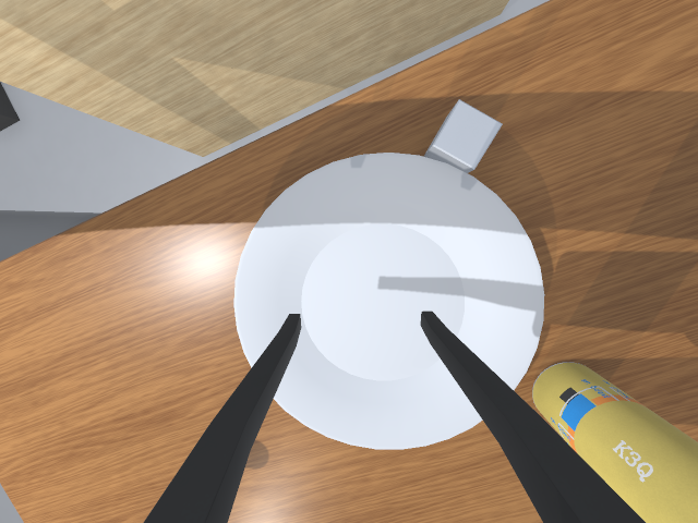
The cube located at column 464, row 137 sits 180 millimeters from the camera.
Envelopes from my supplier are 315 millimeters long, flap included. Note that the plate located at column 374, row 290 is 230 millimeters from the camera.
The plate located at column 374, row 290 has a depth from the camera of 230 millimeters.
